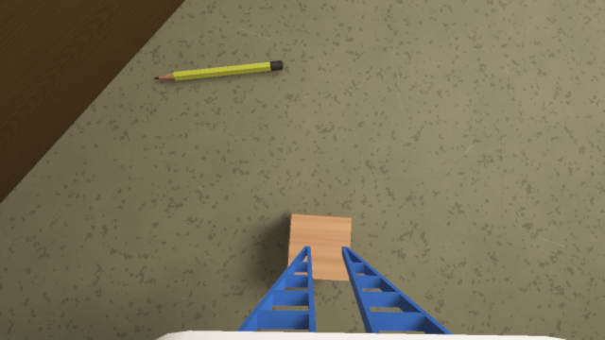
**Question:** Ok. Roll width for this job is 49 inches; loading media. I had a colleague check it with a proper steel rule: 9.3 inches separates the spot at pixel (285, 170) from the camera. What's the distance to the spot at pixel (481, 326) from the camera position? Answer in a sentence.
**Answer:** Seen from the camera, the spot at pixel (481, 326) lies at a depth of 9 inches.

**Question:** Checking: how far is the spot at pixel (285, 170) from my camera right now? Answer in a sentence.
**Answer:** In camera coordinates, the spot at pixel (285, 170) has a depth of 9.3 inches.

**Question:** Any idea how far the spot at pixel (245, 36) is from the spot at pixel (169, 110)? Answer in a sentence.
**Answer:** The 3D distance between the spot at pixel (245, 36) and the spot at pixel (169, 110) comes to 3.8 inches.

